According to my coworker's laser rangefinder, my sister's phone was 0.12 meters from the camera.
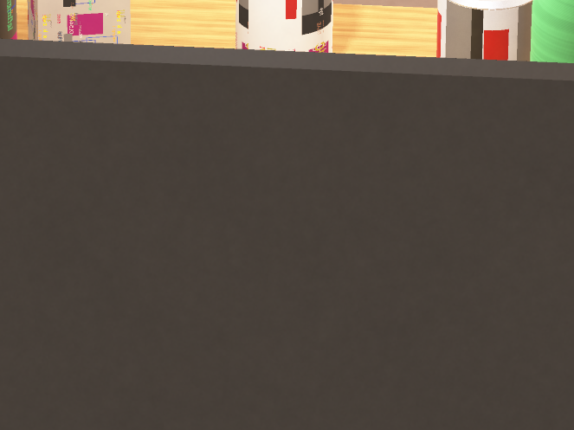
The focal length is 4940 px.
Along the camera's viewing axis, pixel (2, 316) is 2.6 meters out.
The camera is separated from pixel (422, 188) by 2.5 meters.
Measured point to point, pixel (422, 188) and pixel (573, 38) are 0.7 meters apart.
